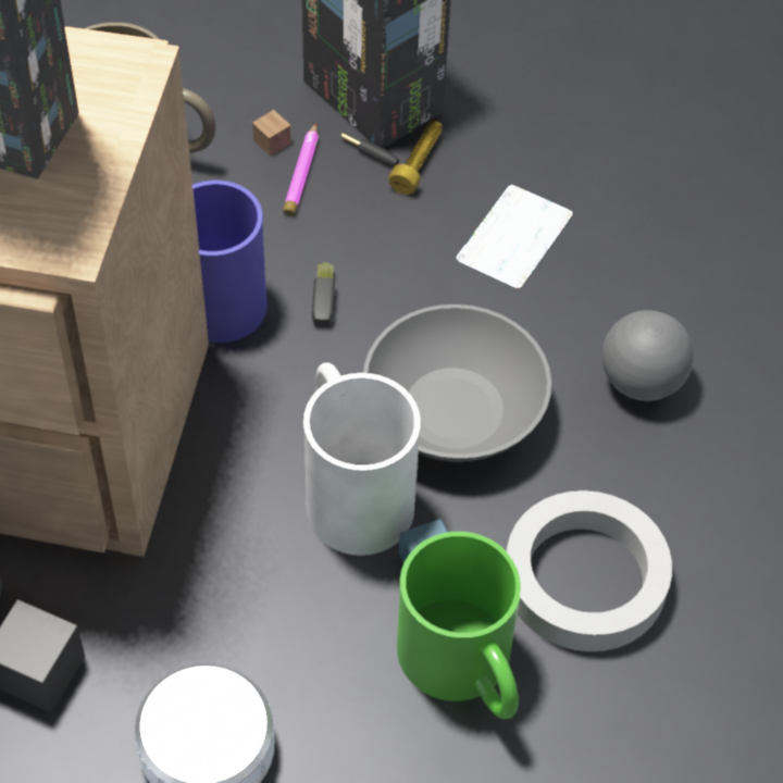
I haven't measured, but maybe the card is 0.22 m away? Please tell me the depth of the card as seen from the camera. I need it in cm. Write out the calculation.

True span ≈ 5.3 cm
Edge pixels: (486, 216), (541, 255)
Span in pixels = sqrt((541 - 486)^2 + (255 - 216)^2) = 67 px
Focal length ≈ 1820 px
Distance = focal length * true span / span in pixels = 1820 * 5.3 / 67 = 144.0 cm
